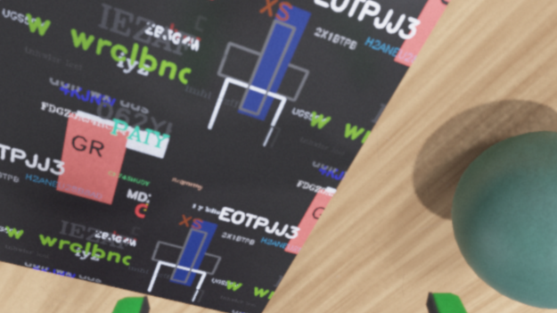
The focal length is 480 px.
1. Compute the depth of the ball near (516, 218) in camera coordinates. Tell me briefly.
Looks like 16.1 centimeters.
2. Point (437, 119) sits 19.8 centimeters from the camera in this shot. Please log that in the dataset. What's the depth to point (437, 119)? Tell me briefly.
19.8 centimeters.
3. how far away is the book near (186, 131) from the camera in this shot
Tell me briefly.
It's 17.7 centimeters away.
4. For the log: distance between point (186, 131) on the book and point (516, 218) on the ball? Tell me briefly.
It comes to 11.8 centimeters.
